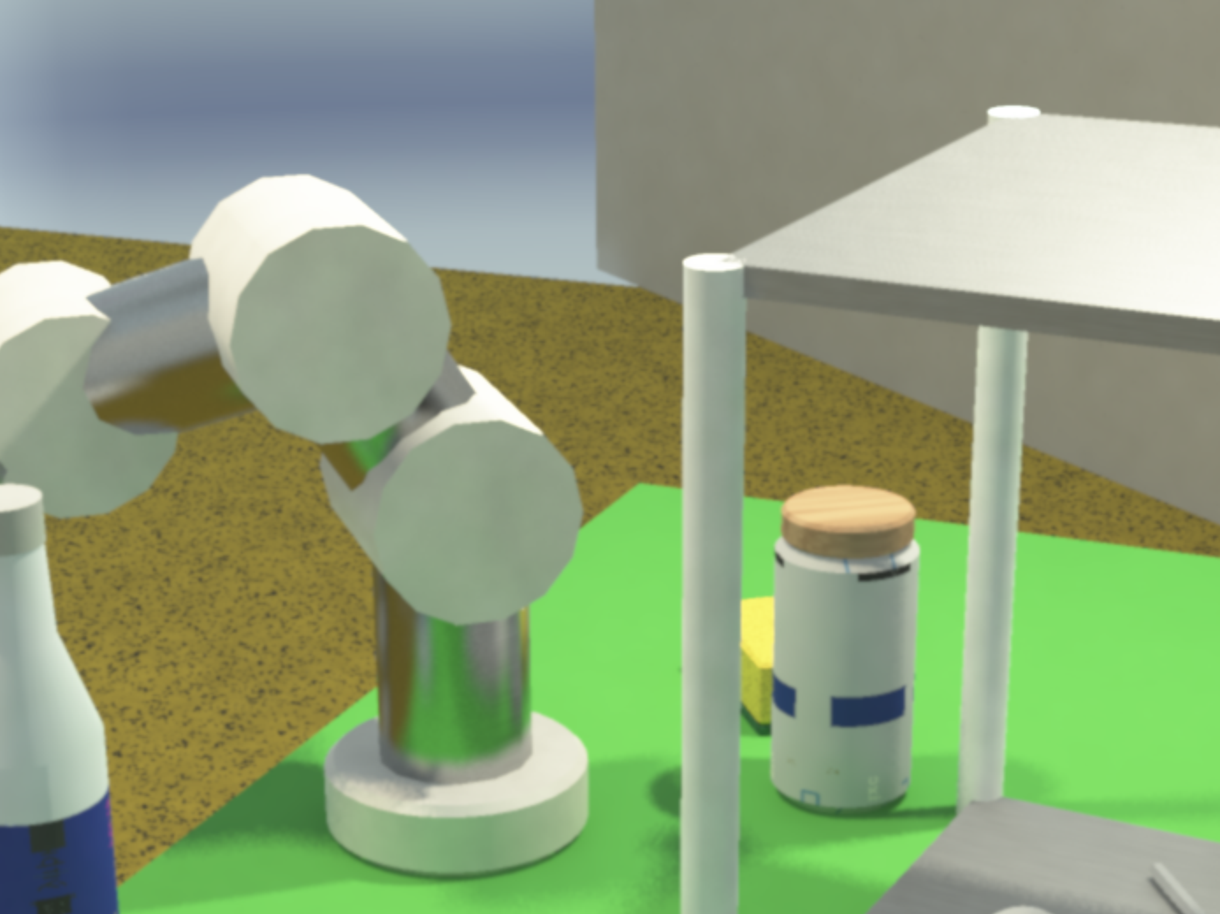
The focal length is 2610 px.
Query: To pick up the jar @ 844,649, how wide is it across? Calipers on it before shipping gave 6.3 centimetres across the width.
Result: 6.3 centimetres.
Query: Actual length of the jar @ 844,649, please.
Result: 14.9 centimetres.
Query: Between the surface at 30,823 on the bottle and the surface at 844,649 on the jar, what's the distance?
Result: 39.7 centimetres.
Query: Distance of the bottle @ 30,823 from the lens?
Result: 95 centimetres.
